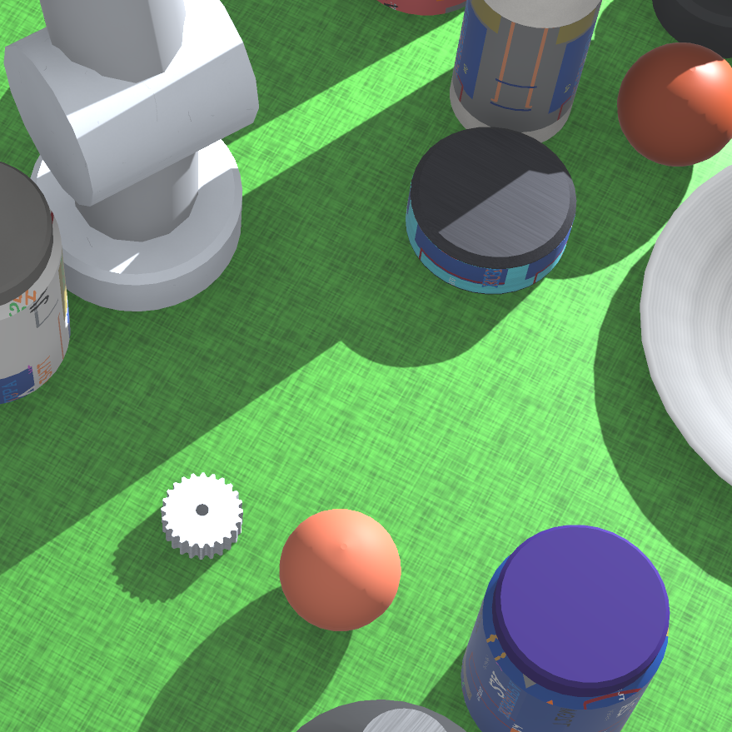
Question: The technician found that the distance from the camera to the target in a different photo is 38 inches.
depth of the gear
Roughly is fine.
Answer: 40 inches

